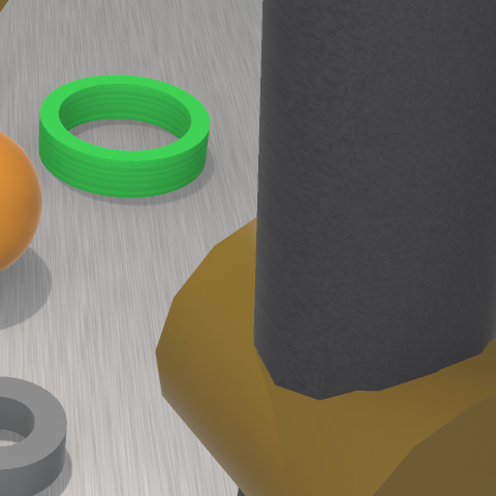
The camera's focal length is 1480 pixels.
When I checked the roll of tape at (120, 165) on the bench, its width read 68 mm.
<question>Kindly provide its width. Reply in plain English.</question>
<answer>68 mm wide.</answer>
